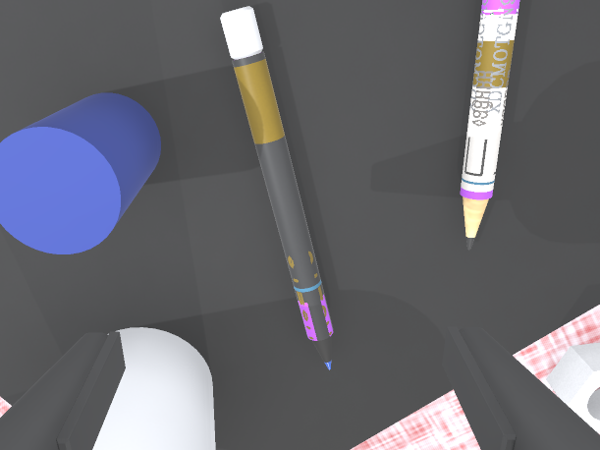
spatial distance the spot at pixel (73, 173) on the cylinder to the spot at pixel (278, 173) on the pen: 7 cm
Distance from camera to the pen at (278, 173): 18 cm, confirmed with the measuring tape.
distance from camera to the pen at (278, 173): 18 cm
